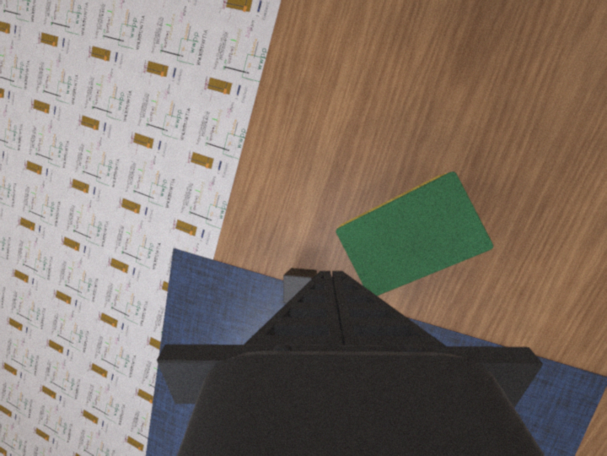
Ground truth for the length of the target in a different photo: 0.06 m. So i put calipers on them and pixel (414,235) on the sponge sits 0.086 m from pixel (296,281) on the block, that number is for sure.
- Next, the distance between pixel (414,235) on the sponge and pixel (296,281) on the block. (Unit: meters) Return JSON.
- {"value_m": 0.086}
